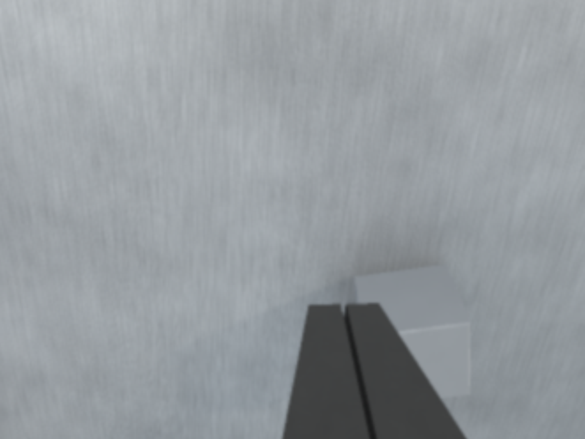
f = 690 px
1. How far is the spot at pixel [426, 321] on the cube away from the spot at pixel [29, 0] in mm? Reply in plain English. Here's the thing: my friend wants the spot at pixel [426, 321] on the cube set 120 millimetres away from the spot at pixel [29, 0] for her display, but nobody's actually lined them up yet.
Straight-line distance, the spot at pixel [426, 321] on the cube to the spot at pixel [29, 0]: 154 millimetres.
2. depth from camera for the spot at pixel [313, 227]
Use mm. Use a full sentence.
The spot at pixel [313, 227] is at a depth of 239 millimetres.
